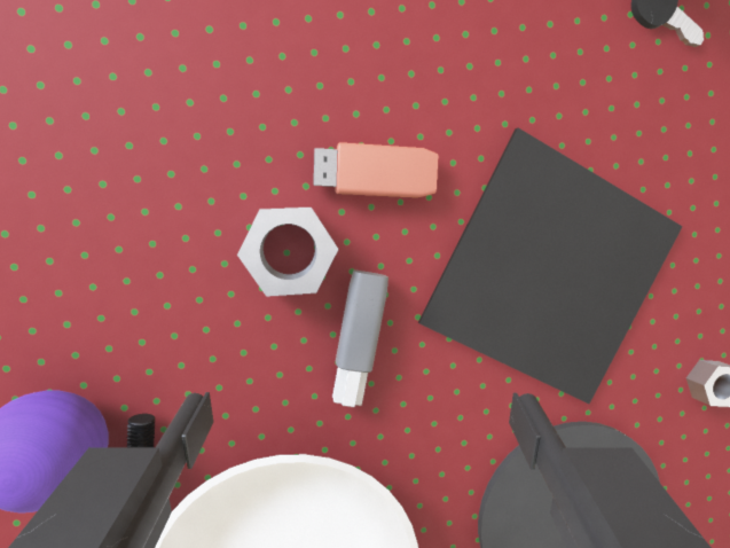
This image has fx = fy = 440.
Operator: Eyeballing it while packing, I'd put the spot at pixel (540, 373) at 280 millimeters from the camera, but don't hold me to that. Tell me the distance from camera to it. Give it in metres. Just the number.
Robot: 0.201
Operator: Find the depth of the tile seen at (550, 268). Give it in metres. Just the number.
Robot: 0.196
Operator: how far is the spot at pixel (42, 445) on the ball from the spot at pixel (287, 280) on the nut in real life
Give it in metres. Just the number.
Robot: 0.093
